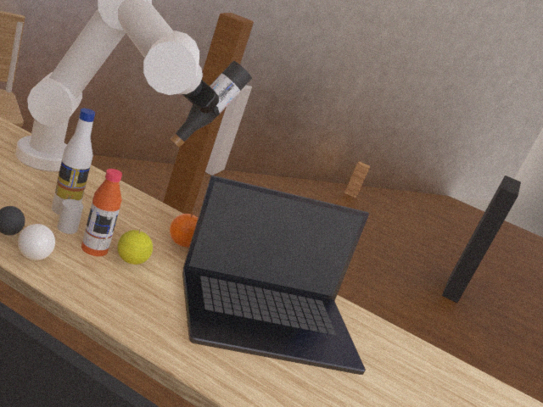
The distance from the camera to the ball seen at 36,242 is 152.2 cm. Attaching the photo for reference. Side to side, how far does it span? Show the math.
Depth: about 152.2 cm (given)
Edge pixels: (23, 229), (49, 254)
Size in pixels = sqrt((49 - 23)^2 + (254 - 229)^2) = 36 px
Focal length: about 650 px
Real size = depth * size in pixels / focal length = 152.2 * 36 / 650 = 8.4 cm
